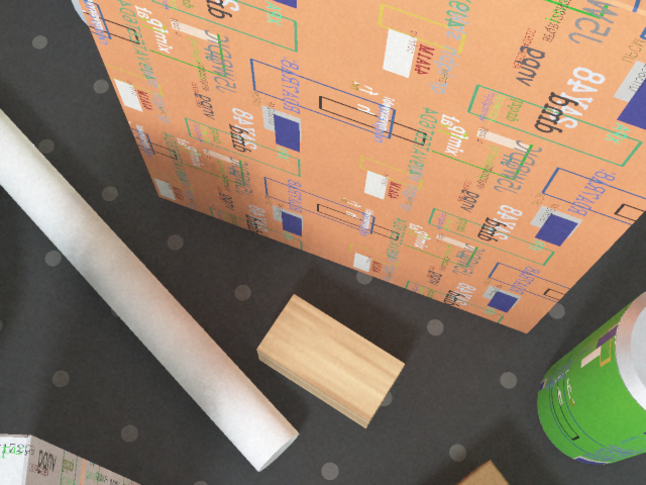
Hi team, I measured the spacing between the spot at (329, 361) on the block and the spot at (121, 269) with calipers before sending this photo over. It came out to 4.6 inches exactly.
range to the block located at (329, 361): 19.6 inches
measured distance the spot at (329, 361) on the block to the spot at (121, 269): 4.6 inches
